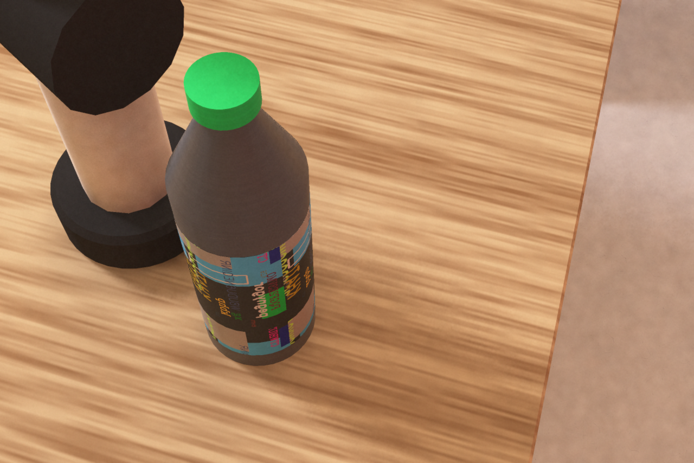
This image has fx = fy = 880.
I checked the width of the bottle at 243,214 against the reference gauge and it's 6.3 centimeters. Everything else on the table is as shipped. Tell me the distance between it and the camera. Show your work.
Real size: about 6.3 cm, as given
Edges: (176, 227), (309, 190)
Size in pixels = sqrt((309 - 176)^2 + (227 - 190)^2) = 138 px
Distance = focal length * real size / size in pixels = 880 * 6.3 / 138 = 40.2 cm
